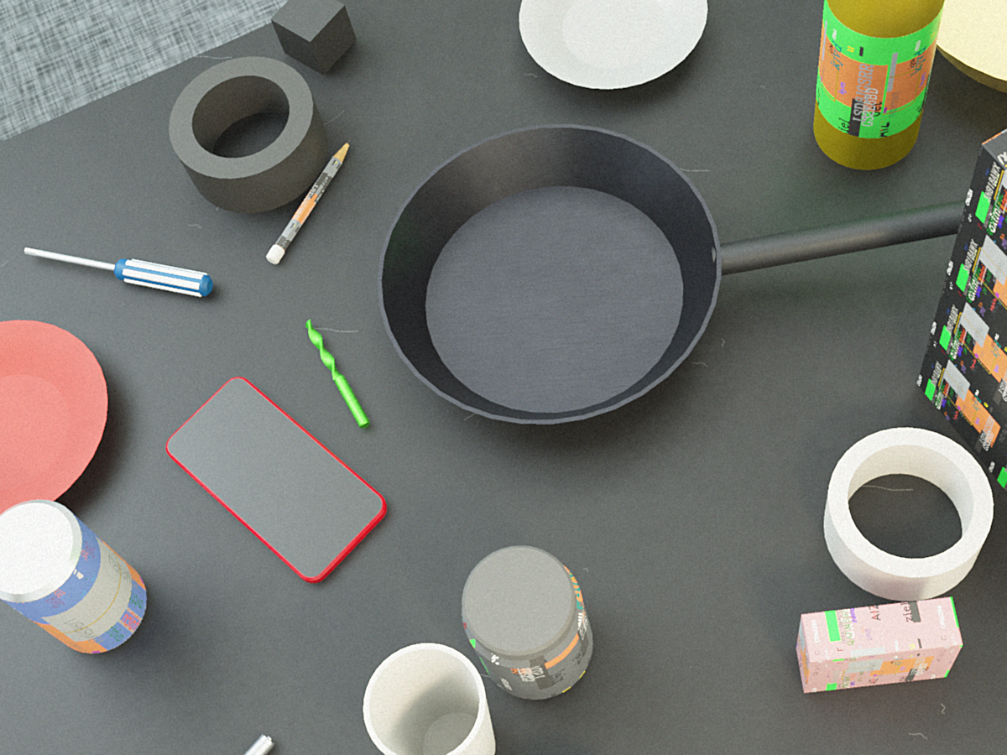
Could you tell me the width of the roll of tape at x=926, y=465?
97 mm

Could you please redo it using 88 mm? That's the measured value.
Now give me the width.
88 mm

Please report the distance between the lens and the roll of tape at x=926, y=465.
867 mm

